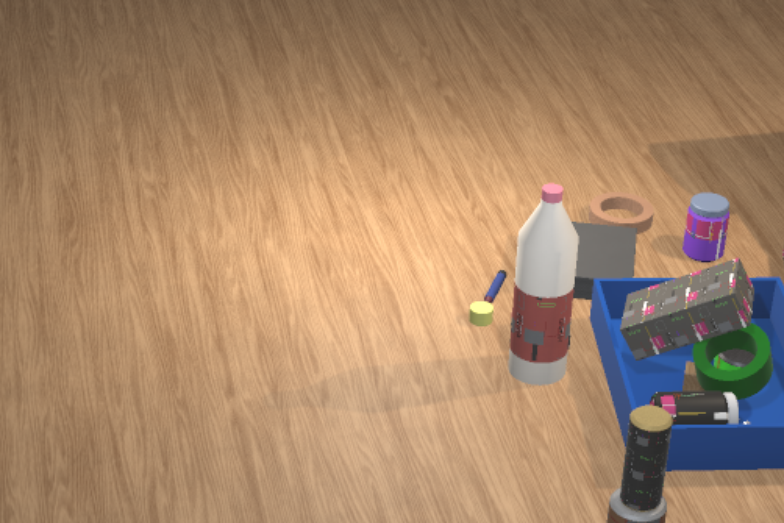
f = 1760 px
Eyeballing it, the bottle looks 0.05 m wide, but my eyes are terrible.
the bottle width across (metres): 0.09
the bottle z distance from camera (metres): 2.56
